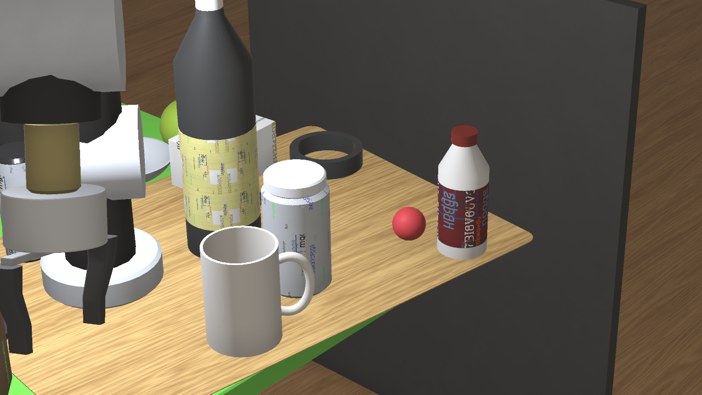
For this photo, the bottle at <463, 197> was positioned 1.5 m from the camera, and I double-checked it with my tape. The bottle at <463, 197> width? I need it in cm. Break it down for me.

Depth ~ 150.0 cm (given)
Endpoints: (438, 191), (488, 193)
Span in the image = sqrt((488 - 438)**2 + (193 - 191)**2) = 50 px
Focal length ~ 1400 px
Physical span = depth * span in the image / focal length = 150.0 * 50 / 1400 = 5.4 cm
